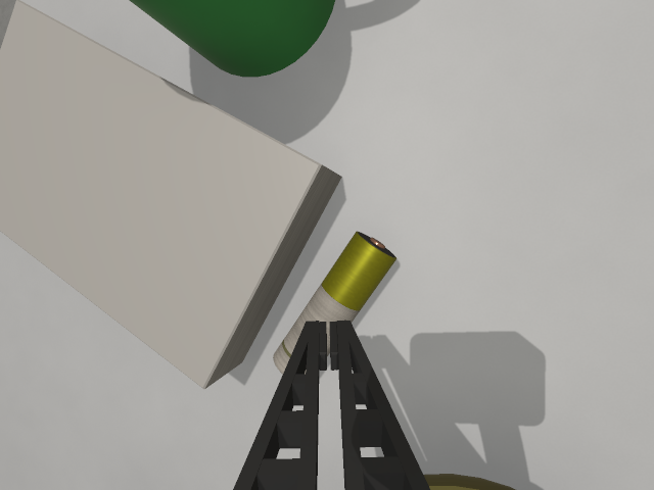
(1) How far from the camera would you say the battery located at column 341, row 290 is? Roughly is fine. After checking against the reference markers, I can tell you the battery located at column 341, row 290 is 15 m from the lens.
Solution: That 15 m doesn't fit this picture. I'd estimate 15 centimetres.
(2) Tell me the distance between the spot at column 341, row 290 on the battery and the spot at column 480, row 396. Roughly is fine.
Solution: 8 centimetres
